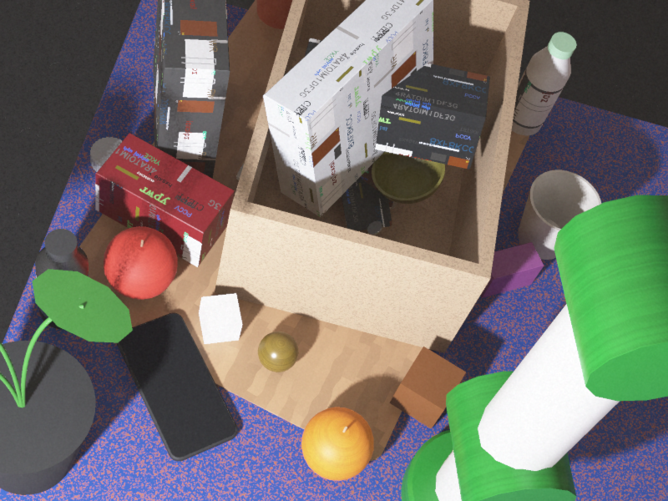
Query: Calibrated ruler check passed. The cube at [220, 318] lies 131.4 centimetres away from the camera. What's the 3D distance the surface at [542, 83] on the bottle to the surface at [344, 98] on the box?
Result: approximately 36.3 centimetres
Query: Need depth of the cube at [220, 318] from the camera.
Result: 131.4 centimetres
